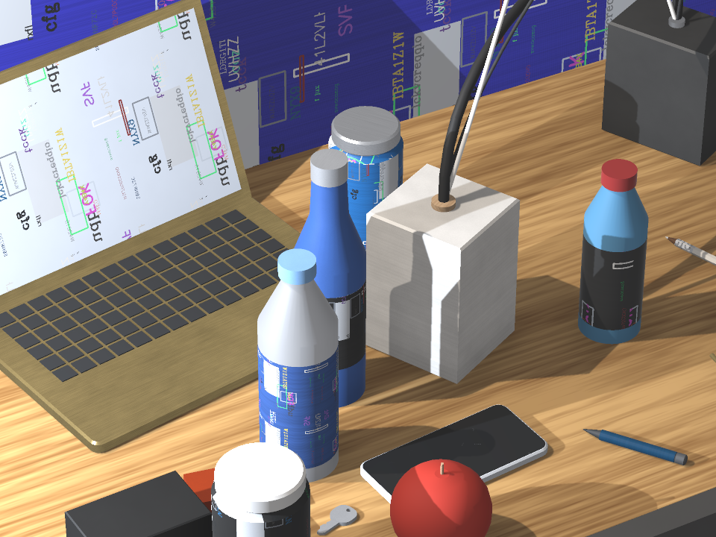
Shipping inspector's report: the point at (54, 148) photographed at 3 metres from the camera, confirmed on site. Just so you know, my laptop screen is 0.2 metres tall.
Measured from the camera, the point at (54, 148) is 3 metres away.
